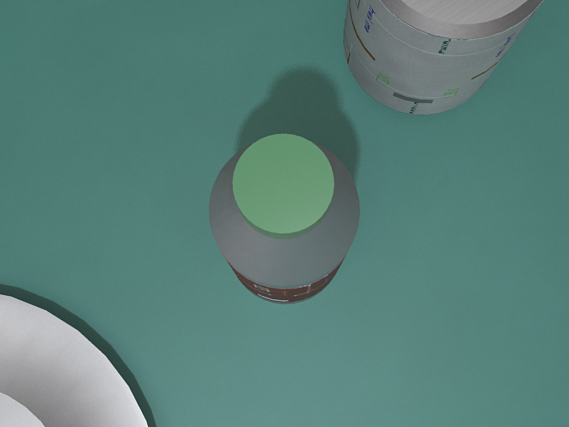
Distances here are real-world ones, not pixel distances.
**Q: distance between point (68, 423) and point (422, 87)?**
21.5 cm.

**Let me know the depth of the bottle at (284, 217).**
26 cm.

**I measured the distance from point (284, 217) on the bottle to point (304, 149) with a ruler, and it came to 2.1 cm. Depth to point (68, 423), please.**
39.6 cm.

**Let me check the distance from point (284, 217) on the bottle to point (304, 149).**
2.1 cm.

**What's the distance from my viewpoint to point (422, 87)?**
38 cm.

